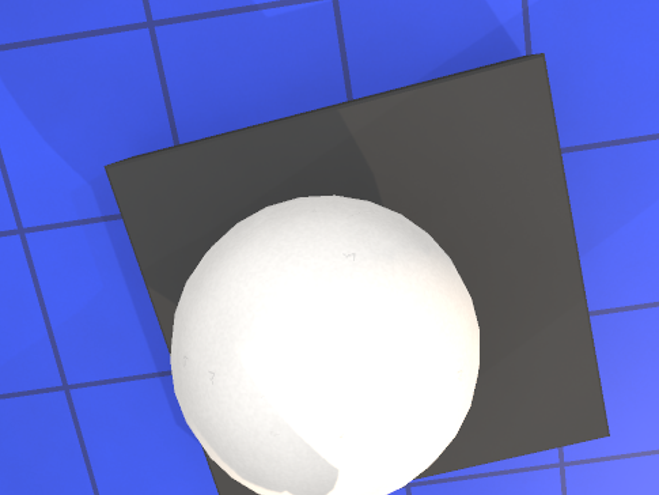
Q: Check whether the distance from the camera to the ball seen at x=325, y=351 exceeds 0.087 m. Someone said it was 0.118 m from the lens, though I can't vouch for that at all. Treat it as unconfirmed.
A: yes
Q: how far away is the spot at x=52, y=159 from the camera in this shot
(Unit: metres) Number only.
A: 0.2
